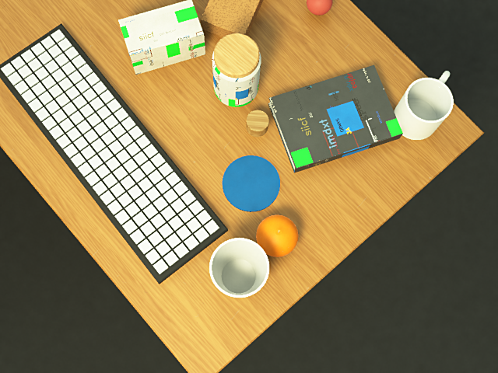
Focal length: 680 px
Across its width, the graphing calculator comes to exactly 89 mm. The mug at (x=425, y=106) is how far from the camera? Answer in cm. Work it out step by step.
Physical size ≈ 8.6 cm
Endpoints: (396, 116), (452, 99)
Size in the image = √((452 − 396)² + (116 − 99)²) = 59 px
Distance = focal length × physical size / size in the image = 680 × 8.6 / 59 = 99.1 cm
